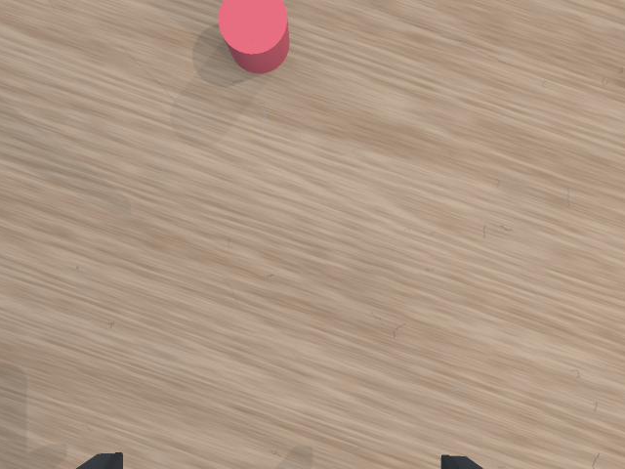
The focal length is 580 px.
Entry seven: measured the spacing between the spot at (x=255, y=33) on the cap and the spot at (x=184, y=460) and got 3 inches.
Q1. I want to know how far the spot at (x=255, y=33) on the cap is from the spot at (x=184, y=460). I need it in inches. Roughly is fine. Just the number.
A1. 3

